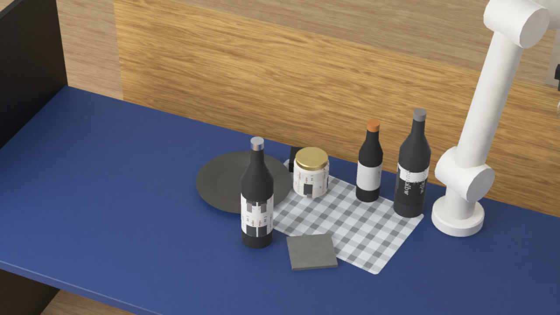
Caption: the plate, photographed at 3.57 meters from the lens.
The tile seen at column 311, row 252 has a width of 0.15 meters.
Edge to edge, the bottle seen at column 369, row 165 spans 0.08 meters.
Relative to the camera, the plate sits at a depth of 3.57 meters.
